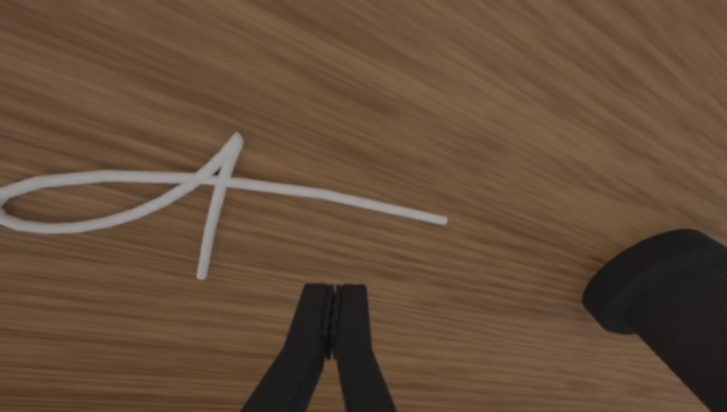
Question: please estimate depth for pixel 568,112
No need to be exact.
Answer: 13cm

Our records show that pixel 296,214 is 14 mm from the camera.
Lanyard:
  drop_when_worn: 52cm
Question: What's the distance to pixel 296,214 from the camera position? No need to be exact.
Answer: 14 mm can't be right. It looks like about 14cm.

